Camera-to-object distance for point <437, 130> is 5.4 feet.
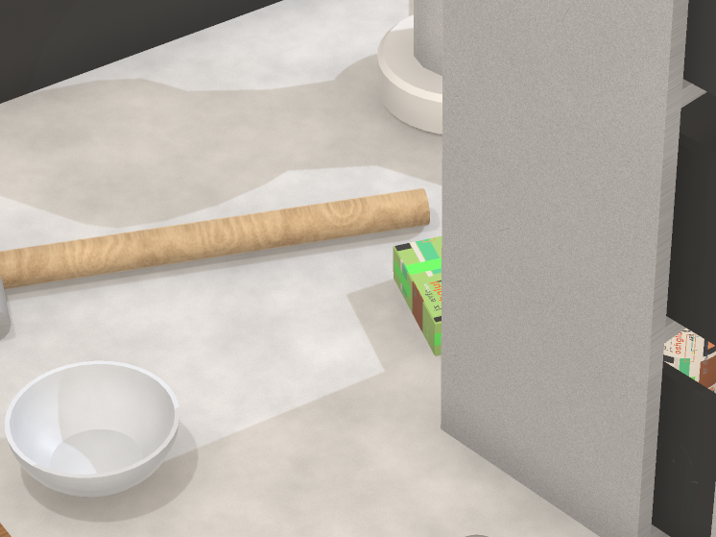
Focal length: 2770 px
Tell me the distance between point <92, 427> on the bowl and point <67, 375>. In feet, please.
0.1 feet
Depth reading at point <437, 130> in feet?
5.4 feet
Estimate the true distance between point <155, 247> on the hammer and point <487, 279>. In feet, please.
0.8 feet
